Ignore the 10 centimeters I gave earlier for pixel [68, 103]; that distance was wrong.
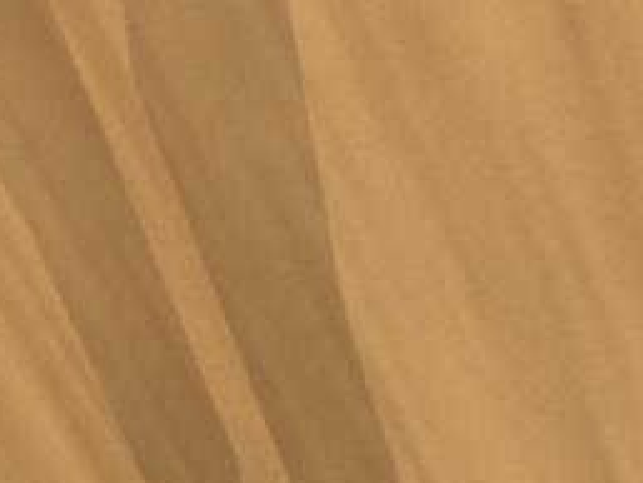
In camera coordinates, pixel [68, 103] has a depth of 11 centimeters.
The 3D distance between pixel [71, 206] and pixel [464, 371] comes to 4 centimeters.
